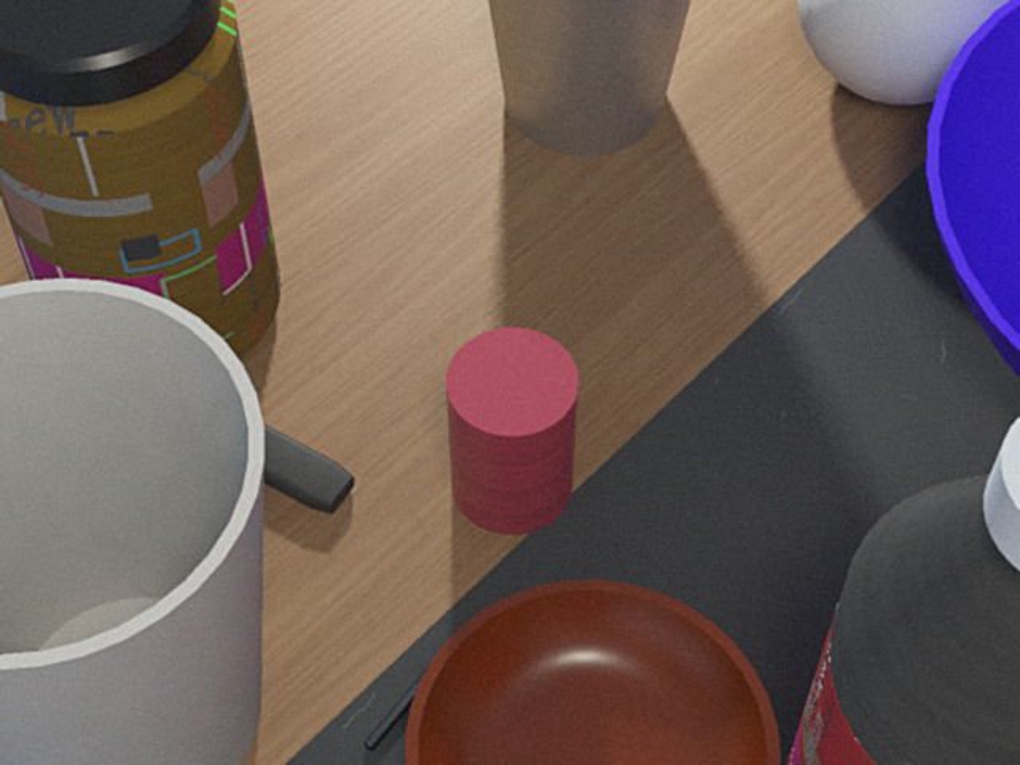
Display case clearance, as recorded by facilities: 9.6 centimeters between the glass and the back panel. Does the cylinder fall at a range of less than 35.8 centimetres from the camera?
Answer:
nope
